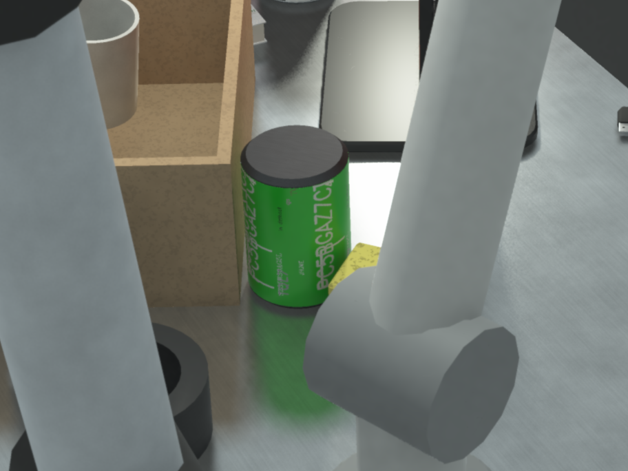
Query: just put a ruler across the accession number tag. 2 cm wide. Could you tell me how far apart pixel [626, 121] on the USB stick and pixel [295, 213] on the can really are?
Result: A straight line from pixel [626, 121] on the USB stick to pixel [295, 213] on the can would be 34.4 cm long.
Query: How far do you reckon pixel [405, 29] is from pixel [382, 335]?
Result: The distance from pixel [405, 29] to pixel [382, 335] is 63 cm.
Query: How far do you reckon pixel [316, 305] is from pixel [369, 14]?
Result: Measured point to point, pixel [316, 305] and pixel [369, 14] are 39.3 cm apart.
